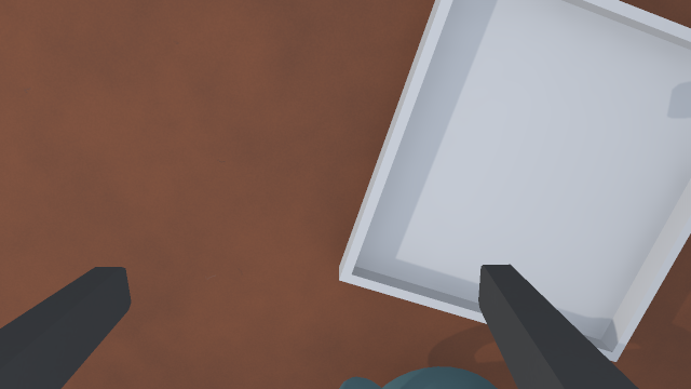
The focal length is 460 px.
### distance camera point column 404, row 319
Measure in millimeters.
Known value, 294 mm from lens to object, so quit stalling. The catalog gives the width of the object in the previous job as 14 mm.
294 millimetres

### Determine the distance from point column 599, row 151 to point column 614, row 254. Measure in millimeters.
66 millimetres

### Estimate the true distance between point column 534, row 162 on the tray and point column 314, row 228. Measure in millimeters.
133 millimetres

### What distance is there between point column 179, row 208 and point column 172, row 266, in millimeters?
38 millimetres

